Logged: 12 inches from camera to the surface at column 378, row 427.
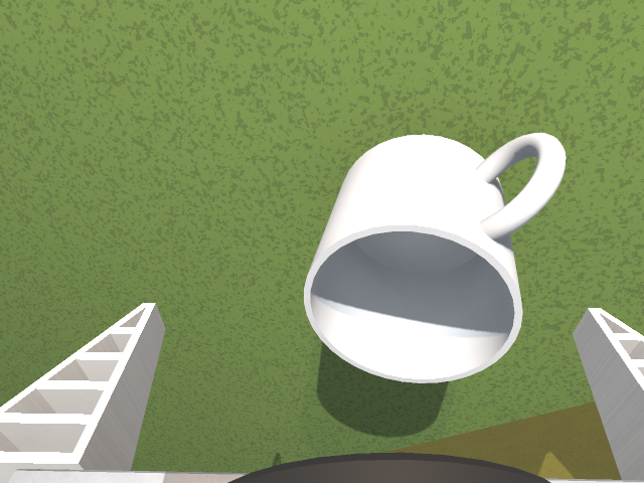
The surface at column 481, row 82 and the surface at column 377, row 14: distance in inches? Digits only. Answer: 1.7
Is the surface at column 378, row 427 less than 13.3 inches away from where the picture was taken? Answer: yep
